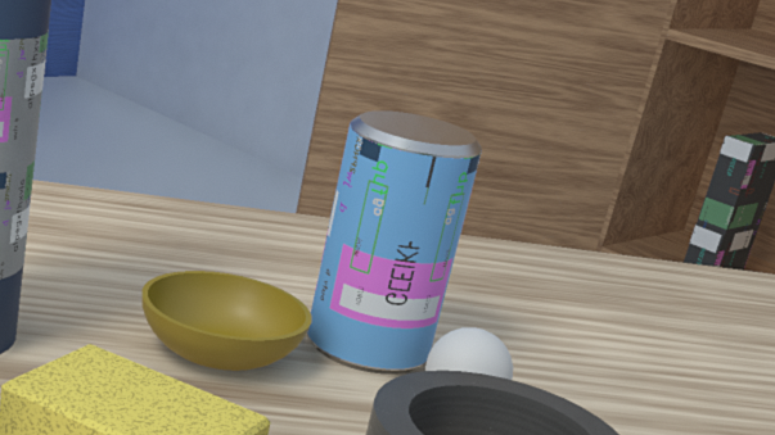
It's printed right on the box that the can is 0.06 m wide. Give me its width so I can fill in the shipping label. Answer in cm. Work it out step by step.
Physical size ≈ 6.0 cm (your figure)
There's nothing to calculate: the width is 6.0 cm.
